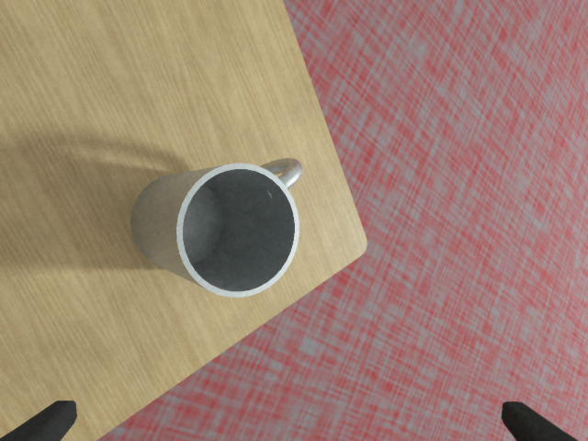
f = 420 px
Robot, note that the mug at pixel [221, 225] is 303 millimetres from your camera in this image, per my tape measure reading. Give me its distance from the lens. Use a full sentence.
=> Relative to the camera, the mug at pixel [221, 225] sits at a depth of 303 millimetres.
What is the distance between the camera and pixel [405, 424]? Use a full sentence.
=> The depth of pixel [405, 424] is 421 millimetres.
